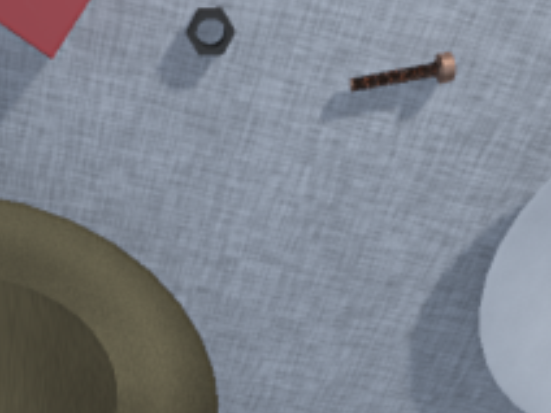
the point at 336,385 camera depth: 370 mm
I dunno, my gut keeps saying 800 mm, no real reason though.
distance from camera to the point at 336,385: 370 mm
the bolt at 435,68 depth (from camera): 300 mm
